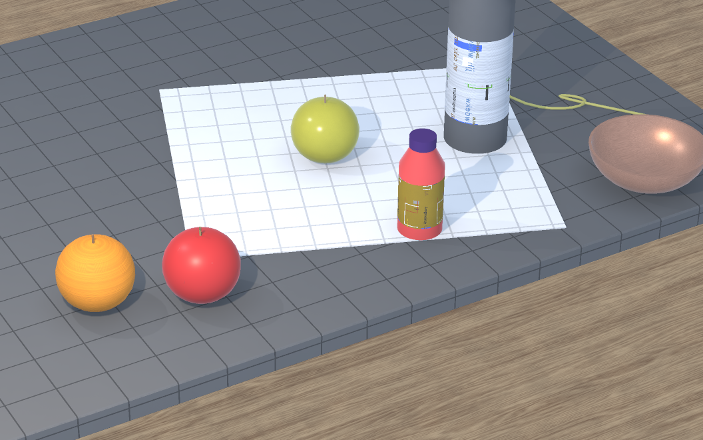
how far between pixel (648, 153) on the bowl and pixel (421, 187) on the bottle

0.33 m or so.

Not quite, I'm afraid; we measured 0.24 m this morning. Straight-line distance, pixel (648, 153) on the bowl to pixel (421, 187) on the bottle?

It comes to 0.24 m.

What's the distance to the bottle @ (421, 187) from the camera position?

1.63 m from the camera.

